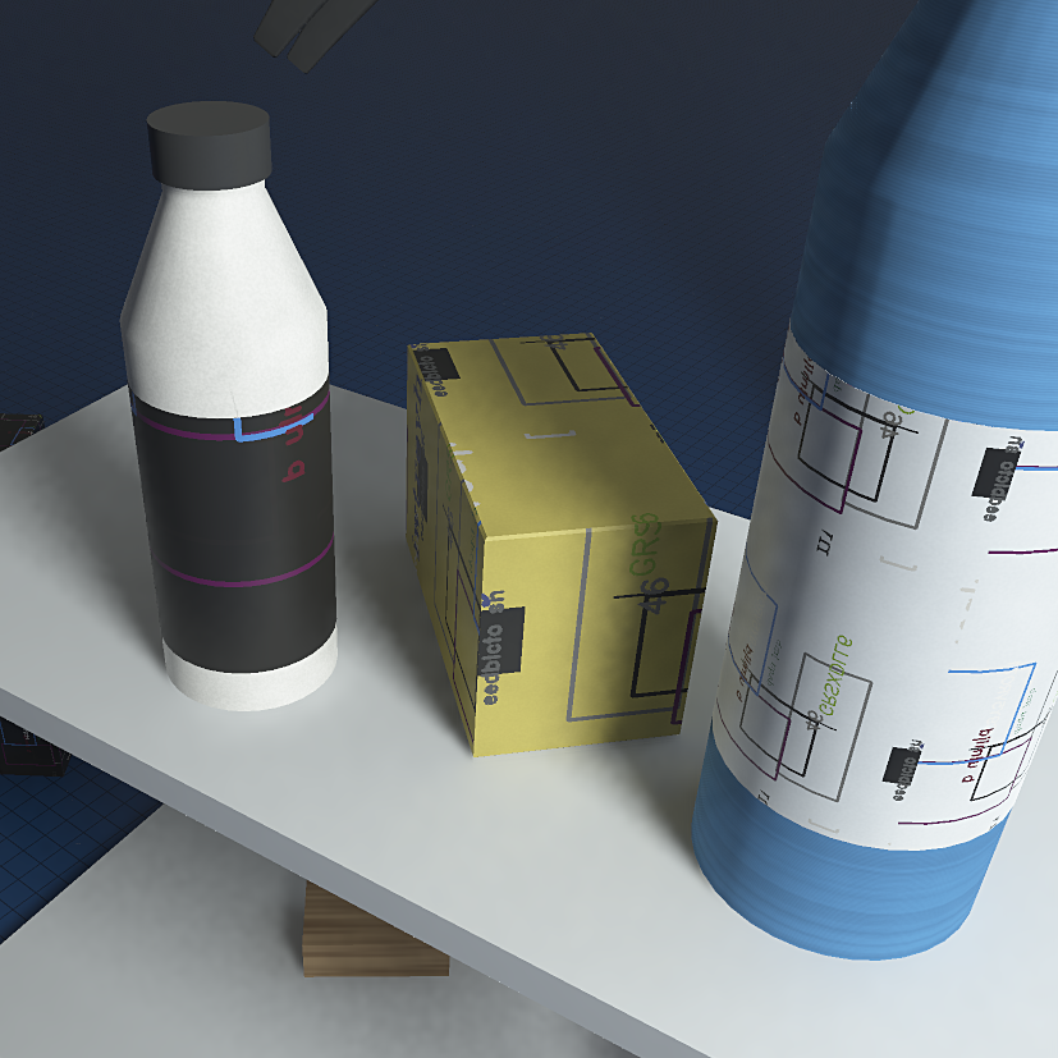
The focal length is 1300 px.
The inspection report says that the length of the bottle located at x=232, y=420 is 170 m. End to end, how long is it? That 170 m doesn't fit this picture. I'd estimate 173 millimetres.
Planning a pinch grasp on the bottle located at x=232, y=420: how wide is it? ~53 millimetres
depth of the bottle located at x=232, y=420 ~340 millimetres
